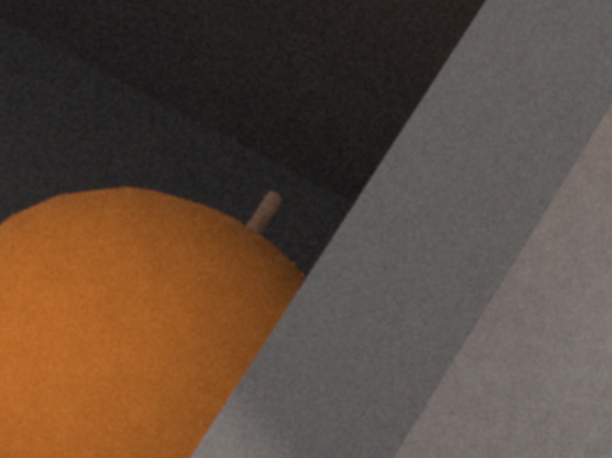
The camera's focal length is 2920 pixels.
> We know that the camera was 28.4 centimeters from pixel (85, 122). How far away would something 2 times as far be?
56.8 centimeters
